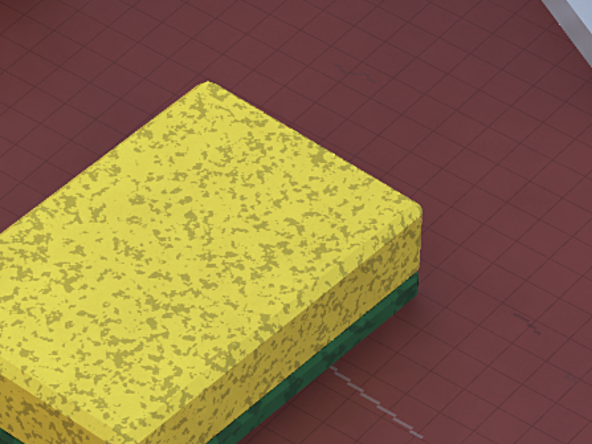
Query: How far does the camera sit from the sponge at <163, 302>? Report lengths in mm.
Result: 946
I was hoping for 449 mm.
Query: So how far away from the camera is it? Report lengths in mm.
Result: 946
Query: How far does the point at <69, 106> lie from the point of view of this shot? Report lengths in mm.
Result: 1023
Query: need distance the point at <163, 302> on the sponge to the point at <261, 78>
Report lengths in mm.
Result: 98
